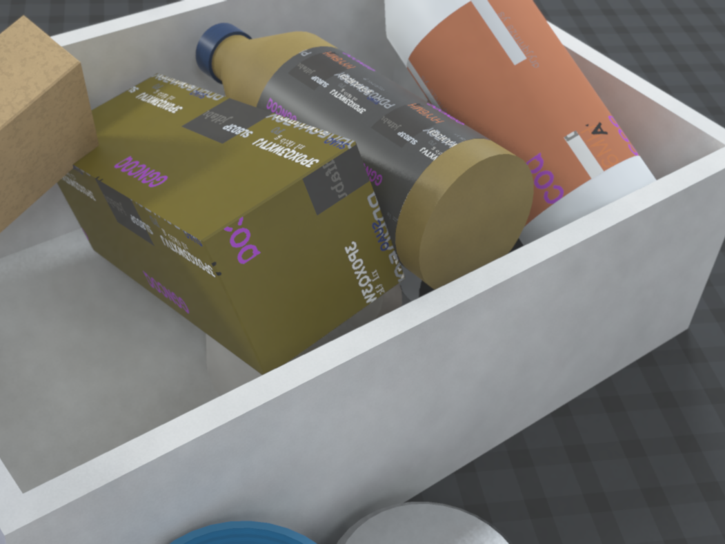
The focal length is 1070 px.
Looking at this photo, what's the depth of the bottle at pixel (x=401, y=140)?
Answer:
roughly 44.7 cm
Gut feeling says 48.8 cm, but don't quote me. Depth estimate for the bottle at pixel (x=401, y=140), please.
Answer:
roughly 44.7 cm
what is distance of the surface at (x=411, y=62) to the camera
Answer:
roughly 53 cm
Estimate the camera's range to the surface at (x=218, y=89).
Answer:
roughly 61.3 cm
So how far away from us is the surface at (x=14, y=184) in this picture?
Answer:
roughly 46.8 cm
